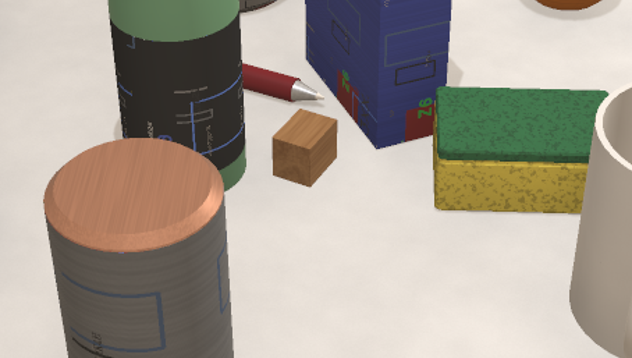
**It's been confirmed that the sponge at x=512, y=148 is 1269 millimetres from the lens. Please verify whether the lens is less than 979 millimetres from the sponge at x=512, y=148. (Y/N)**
N

